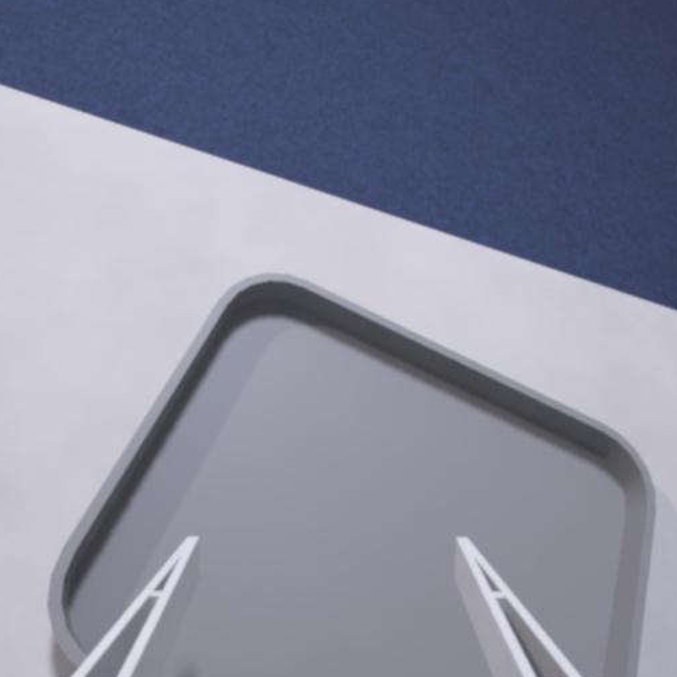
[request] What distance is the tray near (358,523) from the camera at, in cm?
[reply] Estimated at 21.6 centimetres.
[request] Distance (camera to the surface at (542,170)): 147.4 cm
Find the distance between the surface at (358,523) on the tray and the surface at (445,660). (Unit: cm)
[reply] It comes to 5.1 centimetres.
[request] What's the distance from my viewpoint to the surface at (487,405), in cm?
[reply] 25.2 centimetres from the camera.
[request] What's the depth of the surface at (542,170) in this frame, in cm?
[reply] From what you told me, 147.4 centimetres.
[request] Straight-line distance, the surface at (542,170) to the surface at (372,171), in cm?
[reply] It comes to 43 centimetres.
